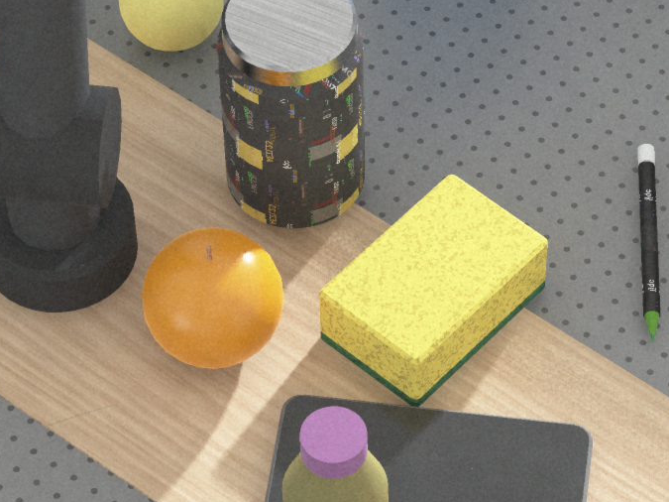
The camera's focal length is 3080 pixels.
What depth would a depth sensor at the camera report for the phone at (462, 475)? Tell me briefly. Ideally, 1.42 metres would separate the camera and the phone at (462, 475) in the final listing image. Maybe 1.52 metres.
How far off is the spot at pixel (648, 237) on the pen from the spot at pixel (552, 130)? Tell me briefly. 0.09 metres or so.
